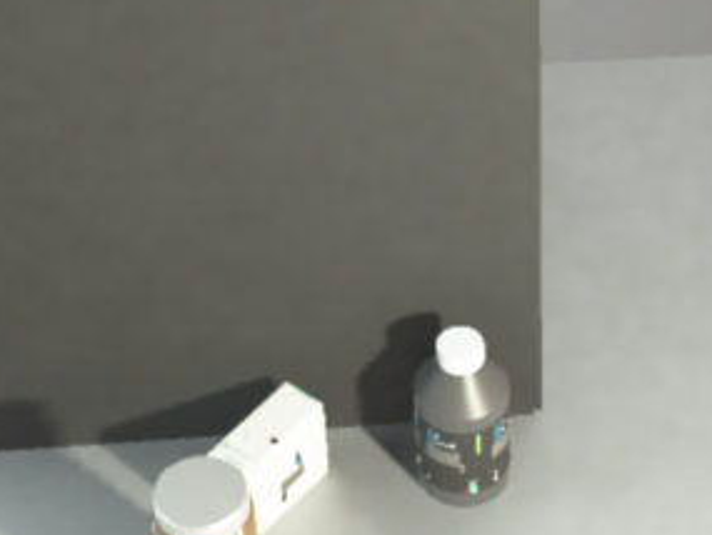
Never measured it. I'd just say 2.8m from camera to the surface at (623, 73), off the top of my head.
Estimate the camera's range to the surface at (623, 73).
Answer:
Approximately 2.35m.
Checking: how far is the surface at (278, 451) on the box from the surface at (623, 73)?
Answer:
Approximately 0.5m.
